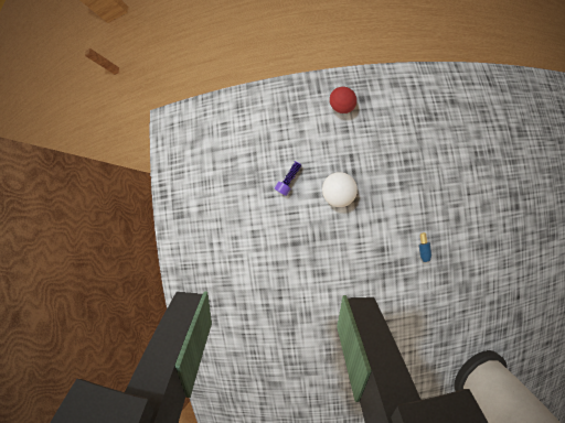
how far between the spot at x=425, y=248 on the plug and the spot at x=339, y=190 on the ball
Around 13.3 cm.

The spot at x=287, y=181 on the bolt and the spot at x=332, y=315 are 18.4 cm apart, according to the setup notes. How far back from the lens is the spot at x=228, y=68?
Depth: 116.7 cm.

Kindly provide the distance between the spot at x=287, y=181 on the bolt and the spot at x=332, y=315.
It comes to 18.4 cm.

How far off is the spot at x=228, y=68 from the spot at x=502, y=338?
It comes to 135.7 cm.

